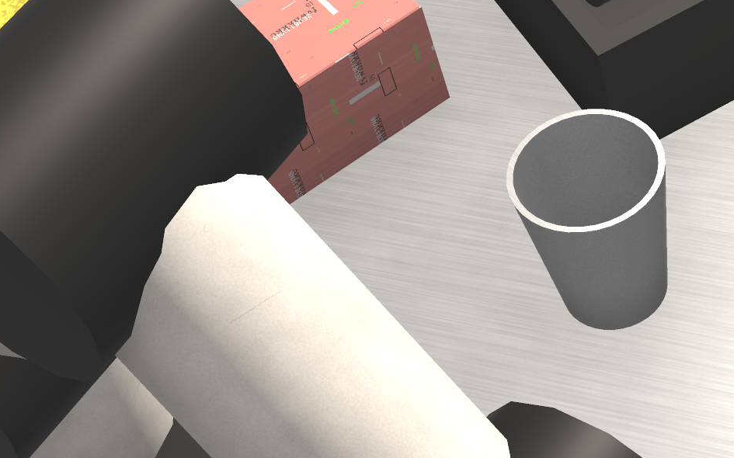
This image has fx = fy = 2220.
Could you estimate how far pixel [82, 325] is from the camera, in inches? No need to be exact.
~28 in
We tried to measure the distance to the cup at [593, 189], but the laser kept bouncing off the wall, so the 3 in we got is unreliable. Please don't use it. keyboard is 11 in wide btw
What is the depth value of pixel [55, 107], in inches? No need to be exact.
~28 in
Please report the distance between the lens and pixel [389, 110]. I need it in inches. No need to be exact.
~44 in
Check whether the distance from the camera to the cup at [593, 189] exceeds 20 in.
Yes
